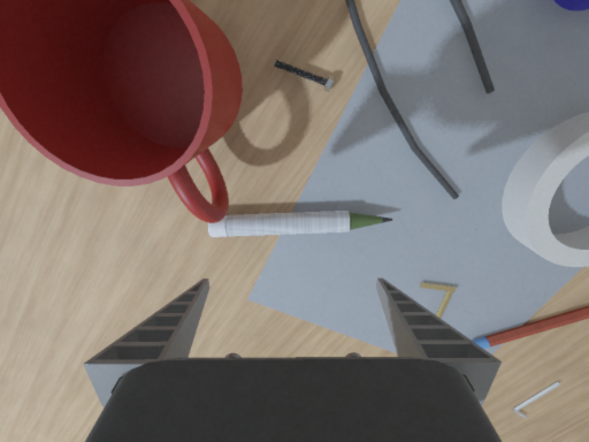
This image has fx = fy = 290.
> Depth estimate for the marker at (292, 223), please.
20.2 centimetres
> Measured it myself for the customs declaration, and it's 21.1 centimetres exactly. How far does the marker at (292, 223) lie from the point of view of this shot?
21.1 centimetres
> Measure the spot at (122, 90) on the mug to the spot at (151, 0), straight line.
5.4 centimetres
